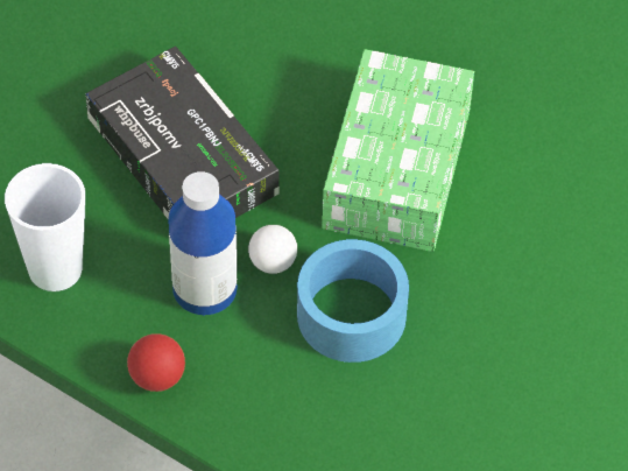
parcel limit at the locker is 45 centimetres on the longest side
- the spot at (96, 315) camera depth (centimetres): 205
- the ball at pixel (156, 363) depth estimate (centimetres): 197
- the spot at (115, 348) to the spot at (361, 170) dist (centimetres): 27
